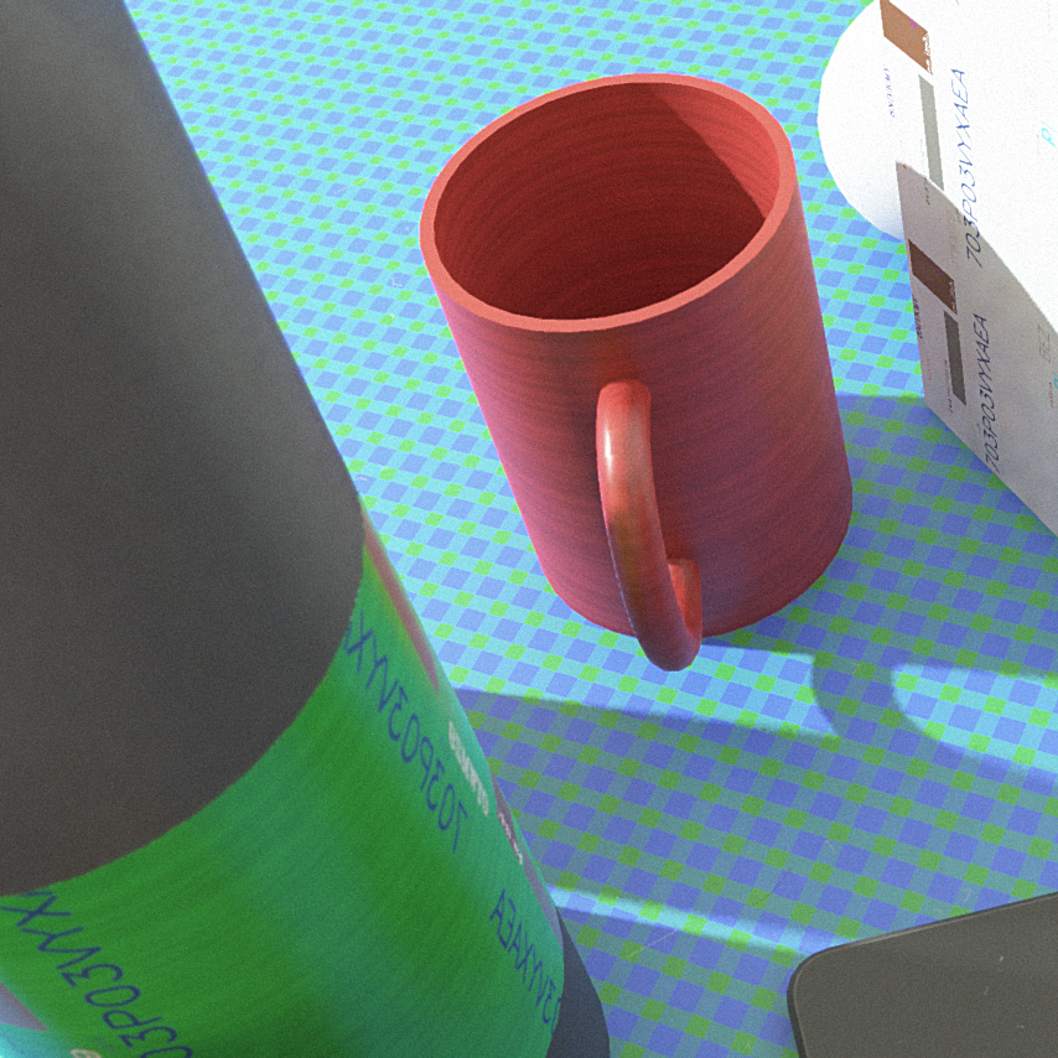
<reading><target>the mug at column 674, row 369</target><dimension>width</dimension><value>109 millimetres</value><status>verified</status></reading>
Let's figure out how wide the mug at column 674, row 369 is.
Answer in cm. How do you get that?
Actual size ≈ 10.9 cm (your figure)
No estimate is needed, so the answer is 10.9 cm.
